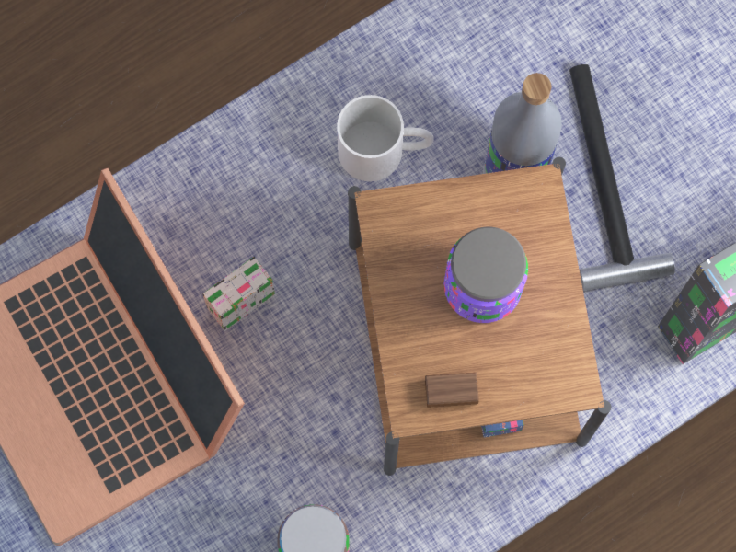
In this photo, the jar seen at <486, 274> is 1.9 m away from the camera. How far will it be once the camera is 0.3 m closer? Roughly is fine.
Going by the figure you gave, it's 1.6 m.
